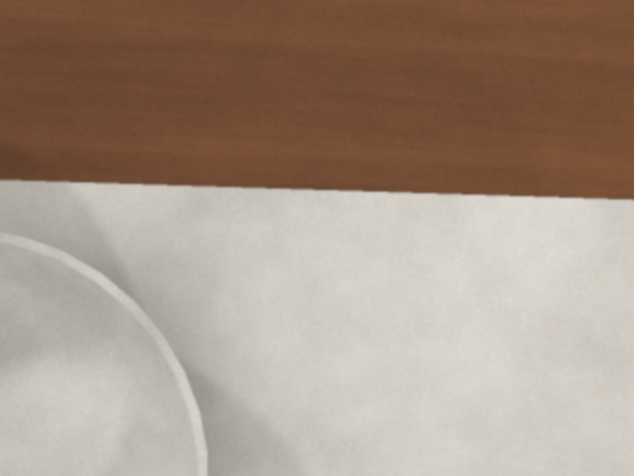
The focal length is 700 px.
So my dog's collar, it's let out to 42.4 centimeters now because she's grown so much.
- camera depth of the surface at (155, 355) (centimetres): 23.3
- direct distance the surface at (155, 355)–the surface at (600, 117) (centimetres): 16.9
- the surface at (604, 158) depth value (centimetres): 23.1
